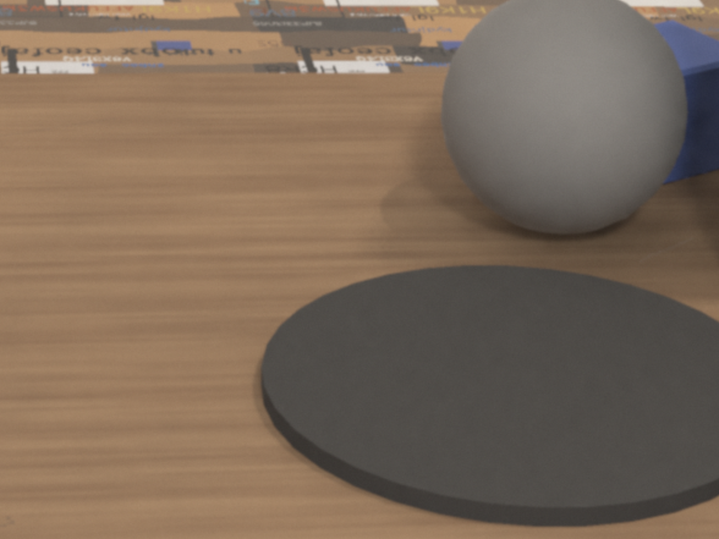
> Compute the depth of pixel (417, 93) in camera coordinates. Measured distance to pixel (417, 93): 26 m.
It looks closer to 26 in, so I'd double-check that 26 m.
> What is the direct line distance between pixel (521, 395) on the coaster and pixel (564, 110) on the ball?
Roughly 2.9 in.
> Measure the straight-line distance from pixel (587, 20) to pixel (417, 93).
approx 4.1 in
